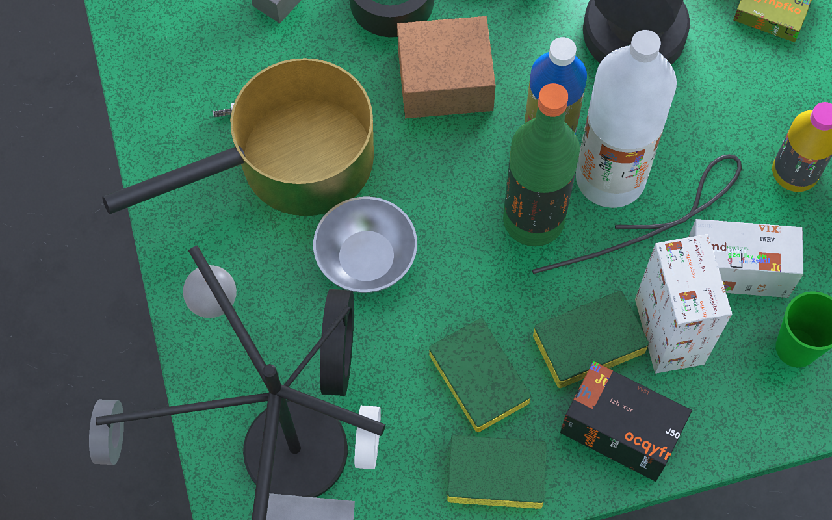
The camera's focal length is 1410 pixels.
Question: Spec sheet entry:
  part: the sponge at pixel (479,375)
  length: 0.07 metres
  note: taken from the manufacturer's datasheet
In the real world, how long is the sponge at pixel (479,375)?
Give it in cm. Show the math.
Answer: Actual size ≈ 7.0 cm (from the question)
Answer: 7.0 cm
